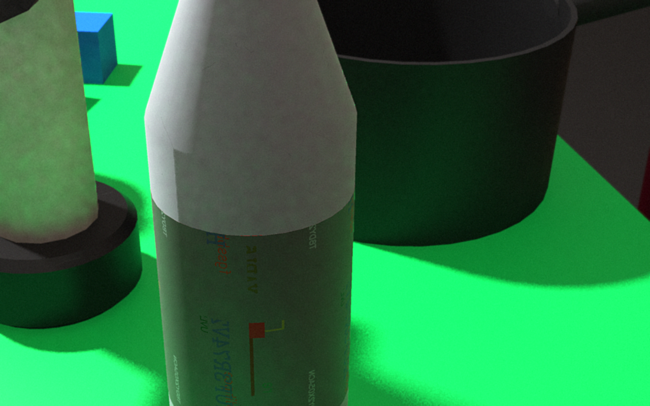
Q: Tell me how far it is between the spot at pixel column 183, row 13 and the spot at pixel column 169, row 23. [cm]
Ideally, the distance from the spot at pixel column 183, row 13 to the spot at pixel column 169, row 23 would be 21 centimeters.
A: About 50.2 cm
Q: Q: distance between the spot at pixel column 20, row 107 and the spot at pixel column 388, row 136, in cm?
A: About 16.1 cm
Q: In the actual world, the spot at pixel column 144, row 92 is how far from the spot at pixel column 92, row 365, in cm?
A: About 27.3 cm
